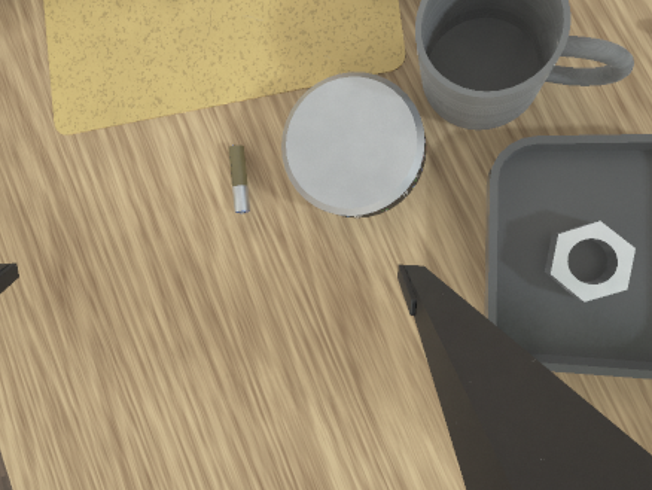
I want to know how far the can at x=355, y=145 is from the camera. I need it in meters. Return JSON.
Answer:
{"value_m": 0.321}
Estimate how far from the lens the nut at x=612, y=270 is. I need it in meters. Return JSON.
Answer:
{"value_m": 0.31}
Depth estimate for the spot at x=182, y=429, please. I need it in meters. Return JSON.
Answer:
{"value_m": 0.382}
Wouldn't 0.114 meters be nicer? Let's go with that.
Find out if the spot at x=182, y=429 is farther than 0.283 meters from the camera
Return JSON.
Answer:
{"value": true}
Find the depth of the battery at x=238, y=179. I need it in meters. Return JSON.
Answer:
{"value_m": 0.362}
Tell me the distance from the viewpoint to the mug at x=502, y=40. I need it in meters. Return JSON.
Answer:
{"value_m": 0.334}
